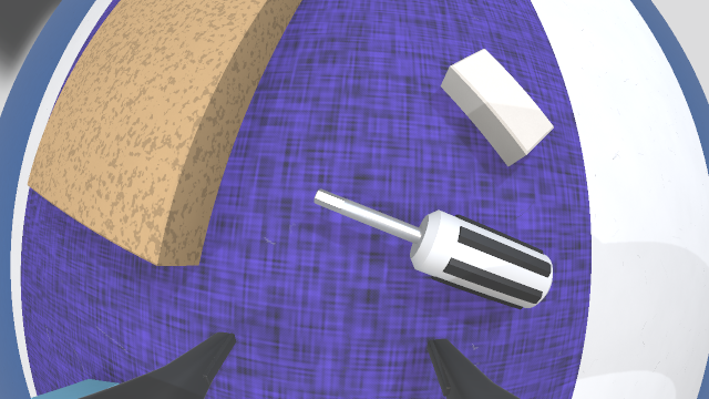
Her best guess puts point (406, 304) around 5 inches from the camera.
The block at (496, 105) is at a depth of 3.8 inches.
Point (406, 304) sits 3.8 inches from the camera.
